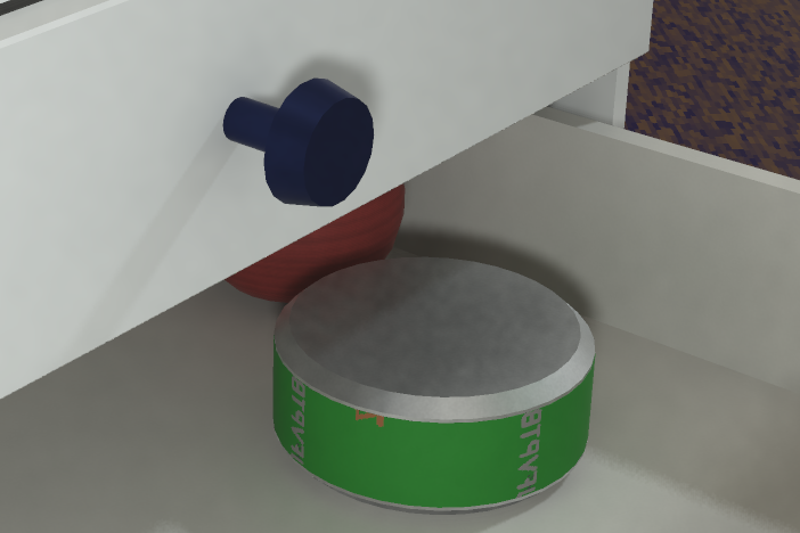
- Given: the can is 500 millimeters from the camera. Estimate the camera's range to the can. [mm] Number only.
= 500
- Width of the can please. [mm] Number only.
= 82
